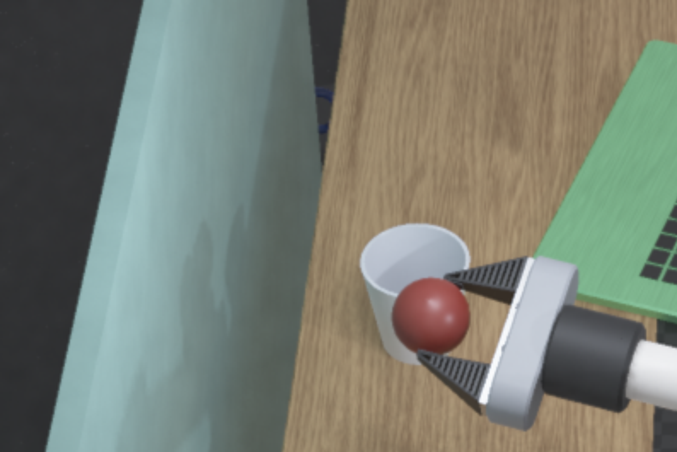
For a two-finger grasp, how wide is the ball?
It's about 0.2 feet across.
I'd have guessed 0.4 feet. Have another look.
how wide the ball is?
The ball: about 0.2 feet.
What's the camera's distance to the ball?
About 7.4 feet from the camera.
